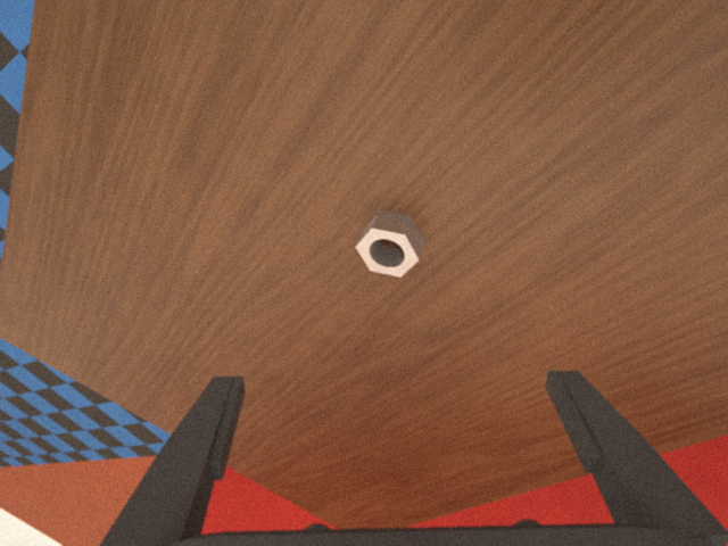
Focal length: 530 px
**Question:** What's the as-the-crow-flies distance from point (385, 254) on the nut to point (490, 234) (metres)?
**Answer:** Approximately 0.05 m.

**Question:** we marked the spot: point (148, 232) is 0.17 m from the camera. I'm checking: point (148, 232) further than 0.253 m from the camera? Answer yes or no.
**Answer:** no

